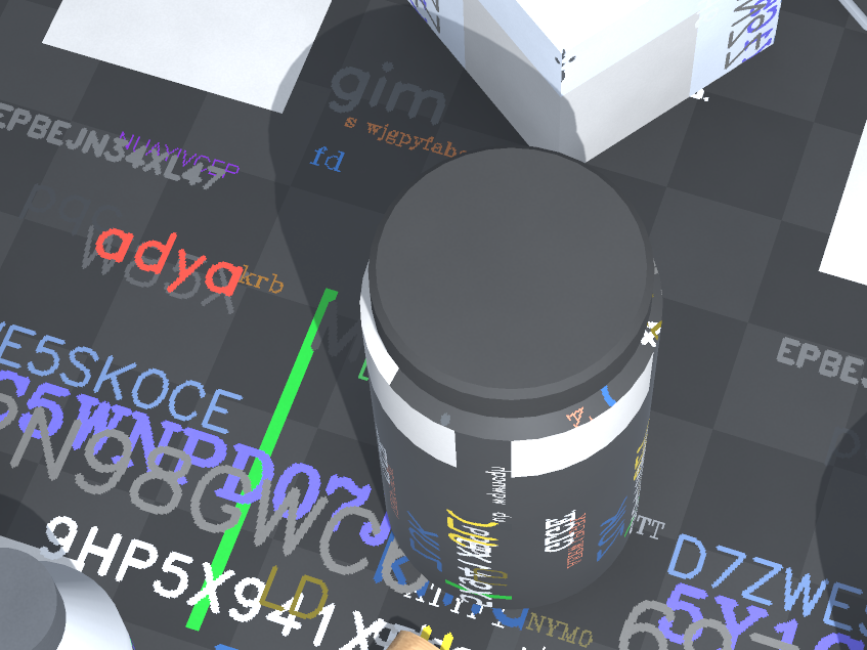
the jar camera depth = 57.3 centimetres
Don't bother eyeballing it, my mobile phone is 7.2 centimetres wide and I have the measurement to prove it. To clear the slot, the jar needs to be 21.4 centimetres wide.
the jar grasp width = 7.6 centimetres
